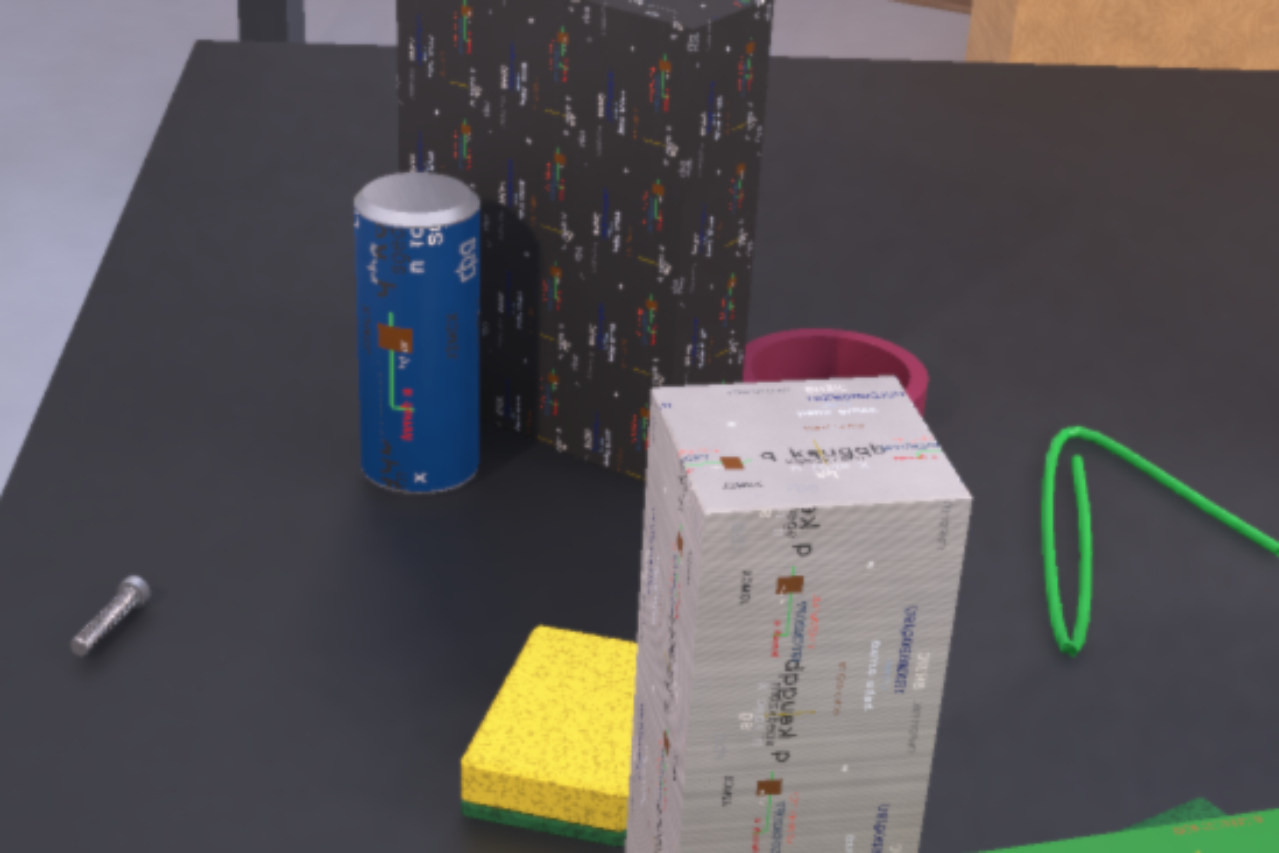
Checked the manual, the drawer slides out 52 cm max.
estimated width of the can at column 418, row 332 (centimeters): 5.2
